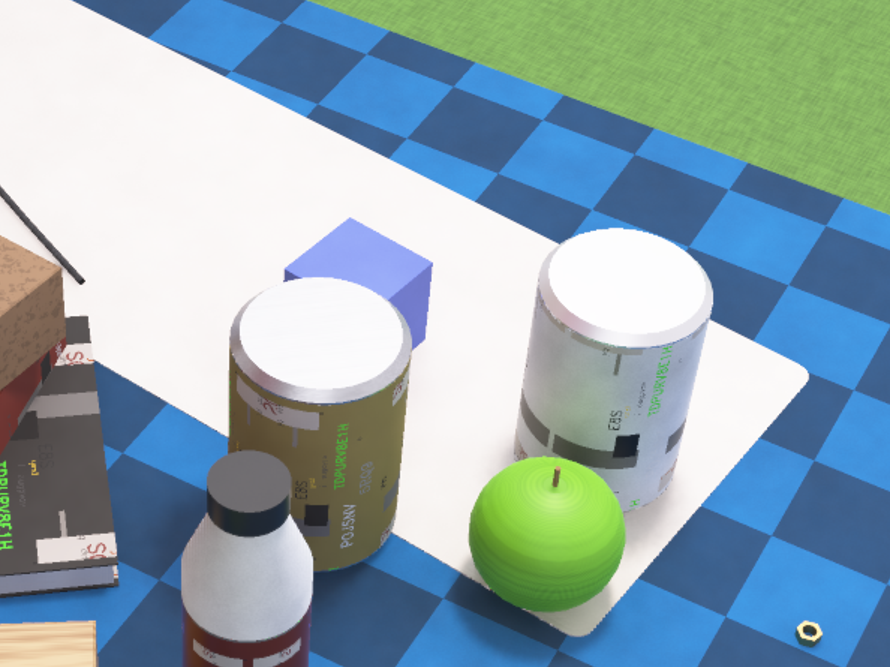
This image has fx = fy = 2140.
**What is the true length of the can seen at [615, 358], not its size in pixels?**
About 10.3 cm.

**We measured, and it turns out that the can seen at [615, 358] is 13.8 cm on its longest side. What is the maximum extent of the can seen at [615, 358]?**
13.8 cm.

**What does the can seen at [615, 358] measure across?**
About 9.6 cm.

